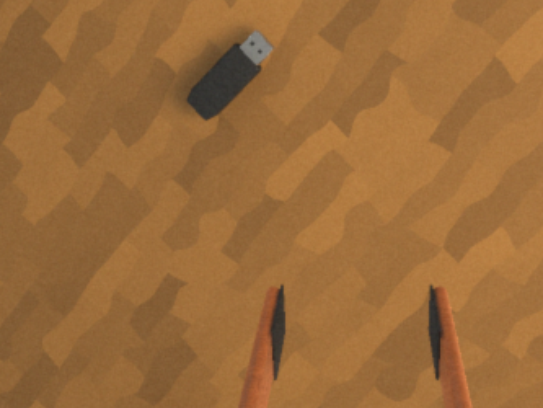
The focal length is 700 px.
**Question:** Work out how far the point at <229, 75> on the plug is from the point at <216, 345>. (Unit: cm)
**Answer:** 14.8 cm.

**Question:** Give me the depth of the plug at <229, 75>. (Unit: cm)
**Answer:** 33.9 cm.

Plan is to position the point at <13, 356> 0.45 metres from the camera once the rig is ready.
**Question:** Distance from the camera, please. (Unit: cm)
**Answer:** 43.8 cm.

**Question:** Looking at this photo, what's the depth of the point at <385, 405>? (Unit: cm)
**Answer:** 37.4 cm.

